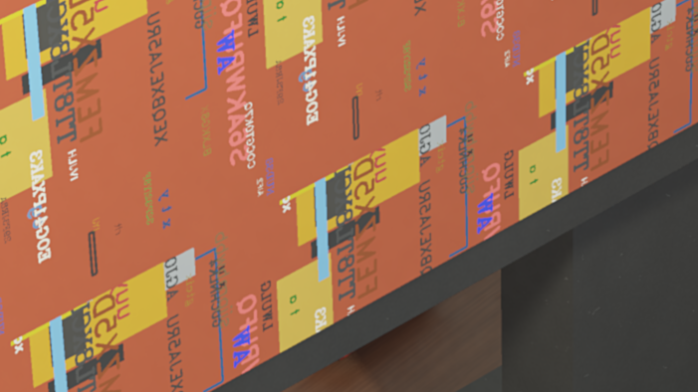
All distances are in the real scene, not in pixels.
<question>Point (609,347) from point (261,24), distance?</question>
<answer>189 mm.</answer>
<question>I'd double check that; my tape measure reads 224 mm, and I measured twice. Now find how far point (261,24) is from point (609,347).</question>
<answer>224 mm.</answer>
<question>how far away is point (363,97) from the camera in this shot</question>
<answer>1041 mm.</answer>
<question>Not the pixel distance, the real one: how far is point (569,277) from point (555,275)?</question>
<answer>6 mm.</answer>
